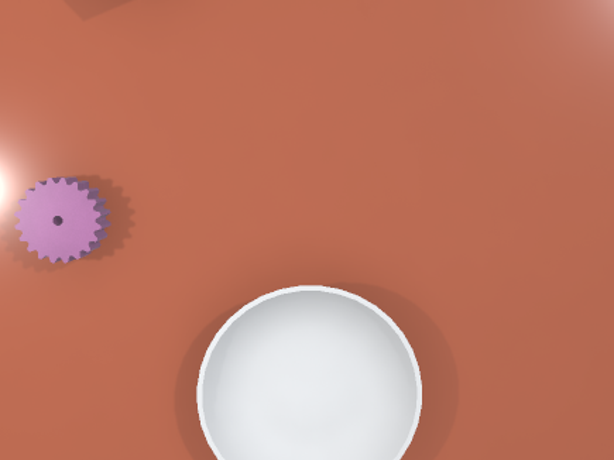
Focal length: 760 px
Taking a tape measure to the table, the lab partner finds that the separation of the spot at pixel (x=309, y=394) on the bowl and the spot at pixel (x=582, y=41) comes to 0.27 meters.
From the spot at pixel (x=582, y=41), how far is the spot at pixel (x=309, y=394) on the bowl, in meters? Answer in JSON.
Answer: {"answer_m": 0.27}
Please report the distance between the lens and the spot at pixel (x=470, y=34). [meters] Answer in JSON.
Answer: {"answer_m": 0.451}
